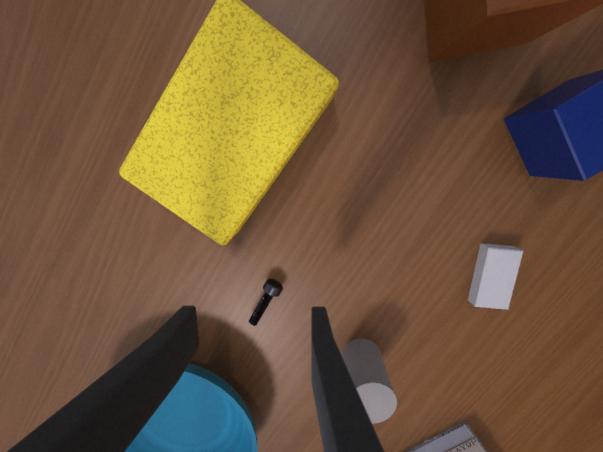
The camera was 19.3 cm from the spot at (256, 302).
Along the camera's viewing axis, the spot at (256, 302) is 19.3 cm out.
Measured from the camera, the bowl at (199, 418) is 21 cm away.
